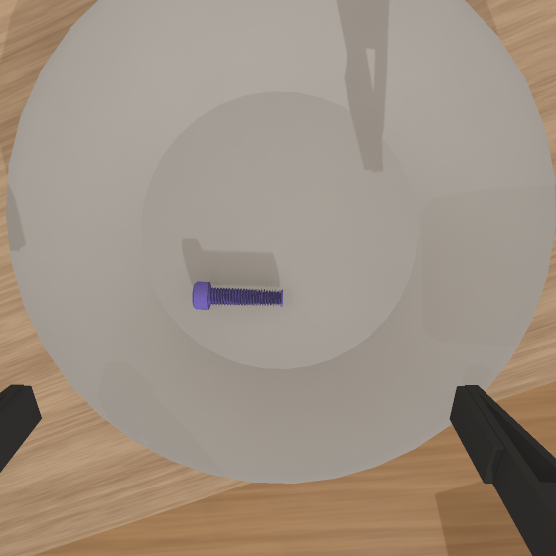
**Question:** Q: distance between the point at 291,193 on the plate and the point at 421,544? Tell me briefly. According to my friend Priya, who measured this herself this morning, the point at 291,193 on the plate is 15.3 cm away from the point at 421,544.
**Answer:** Straight line: 15.3 cm.

